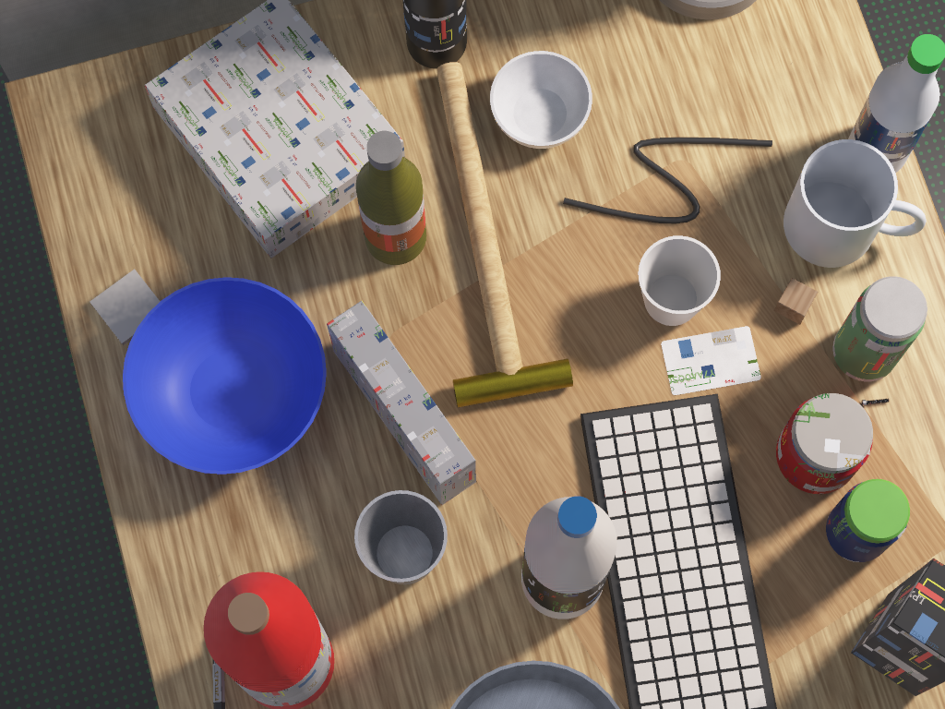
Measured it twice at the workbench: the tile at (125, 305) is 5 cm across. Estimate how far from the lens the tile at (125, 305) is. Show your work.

Real span ≈ 5.0 cm (your figure)
Opposite edges: (106, 323), (150, 289)
Apparent span = √((150 - 106)² + (323 - 289)²) = 56 px
Focal length ≈ 2000 px
Distance = focal length × real span / apparent span = 2000 × 5.0 / 56 = 178.6 cm
